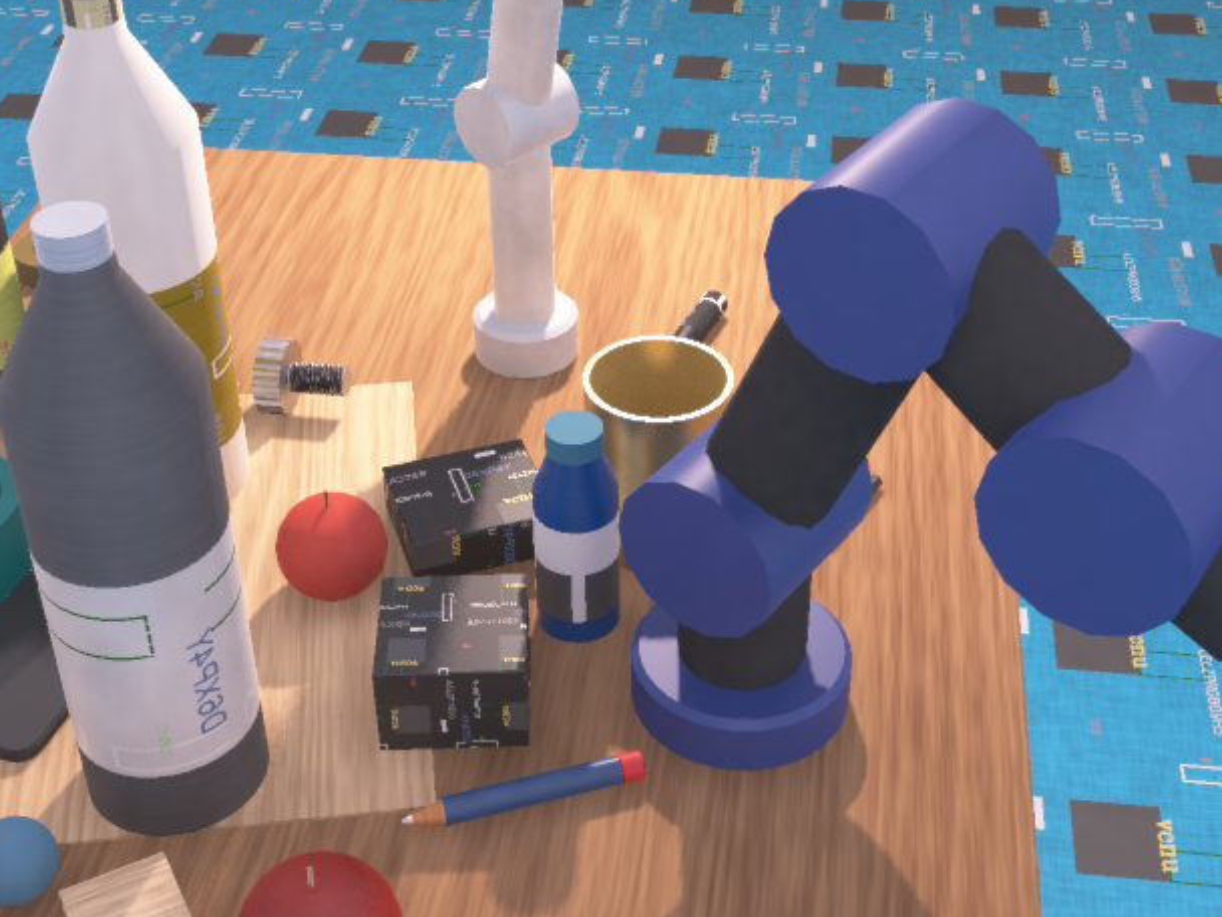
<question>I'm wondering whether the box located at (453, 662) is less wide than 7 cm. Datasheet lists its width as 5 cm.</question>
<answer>Yes.</answer>
